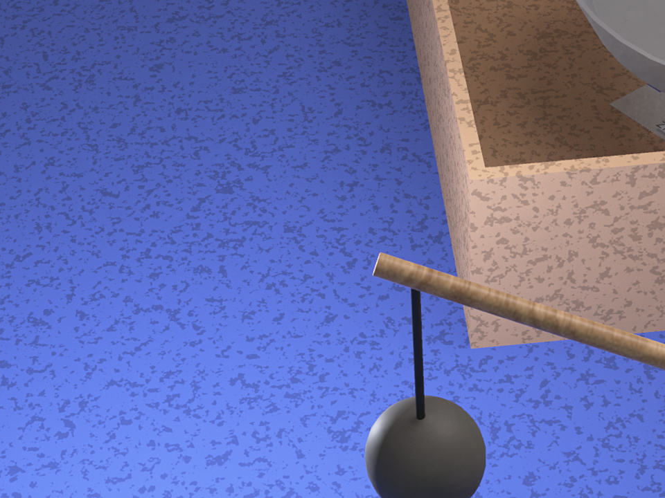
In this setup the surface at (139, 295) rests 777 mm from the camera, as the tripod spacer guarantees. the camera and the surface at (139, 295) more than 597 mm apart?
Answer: yes
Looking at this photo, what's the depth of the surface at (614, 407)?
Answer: It's 695 mm away.
